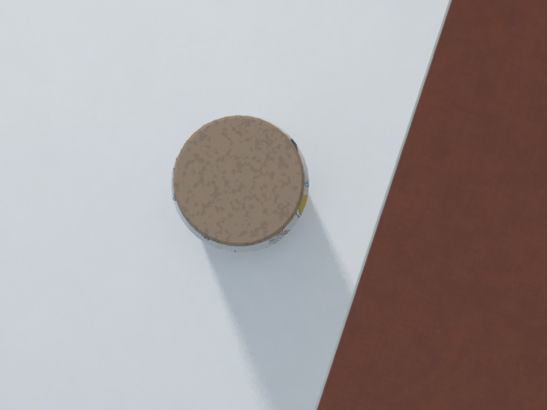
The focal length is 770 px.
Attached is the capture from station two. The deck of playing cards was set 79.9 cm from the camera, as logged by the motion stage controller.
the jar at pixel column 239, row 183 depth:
46.4 cm
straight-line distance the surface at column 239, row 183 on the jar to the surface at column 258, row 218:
2.4 cm
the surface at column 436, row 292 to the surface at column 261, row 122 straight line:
102.2 cm
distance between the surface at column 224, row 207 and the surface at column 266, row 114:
14 cm
